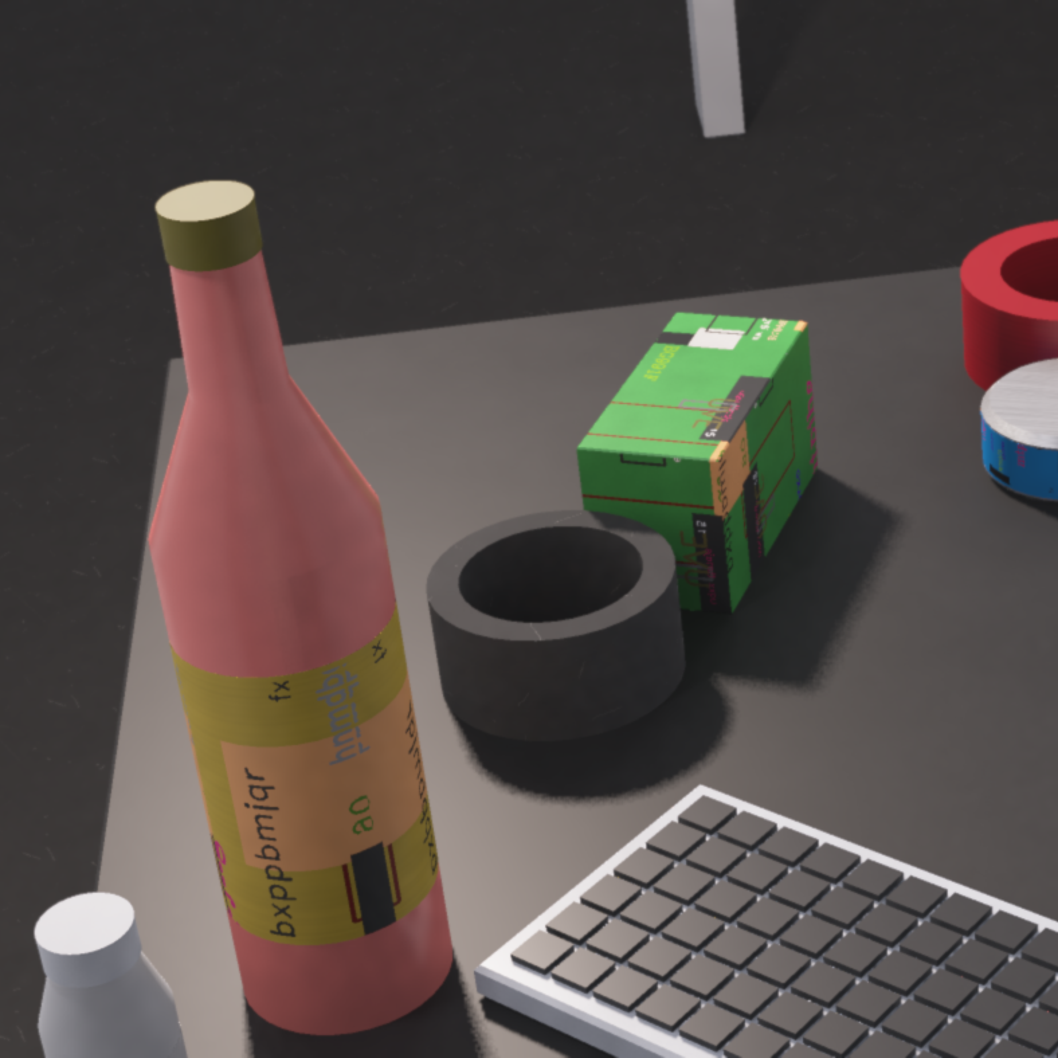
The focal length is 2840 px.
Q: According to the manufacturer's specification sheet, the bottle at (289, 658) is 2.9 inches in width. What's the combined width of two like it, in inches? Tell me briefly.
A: Going by the figure you gave, it's 5.8 inches.
